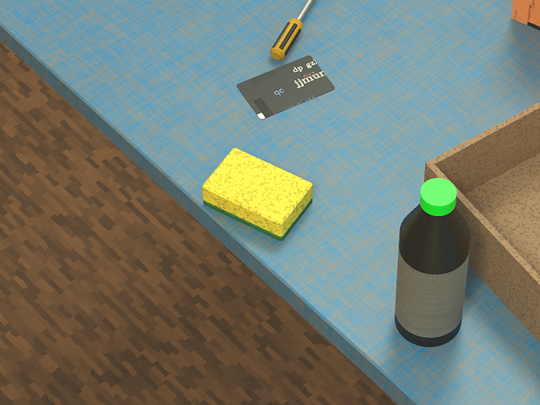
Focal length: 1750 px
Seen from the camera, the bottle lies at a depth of 1.5 m.
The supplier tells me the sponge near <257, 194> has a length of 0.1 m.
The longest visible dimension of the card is 0.1 m.
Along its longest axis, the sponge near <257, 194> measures 0.1 m.
